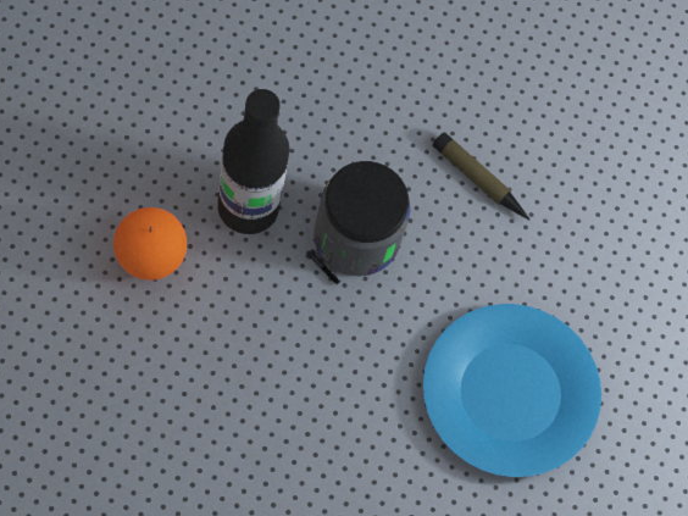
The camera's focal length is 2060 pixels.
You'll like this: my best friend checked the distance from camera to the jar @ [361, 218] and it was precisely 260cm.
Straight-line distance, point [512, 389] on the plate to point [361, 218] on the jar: 31cm.
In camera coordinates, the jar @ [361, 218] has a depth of 260cm.
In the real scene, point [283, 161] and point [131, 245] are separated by 23cm, point to point.
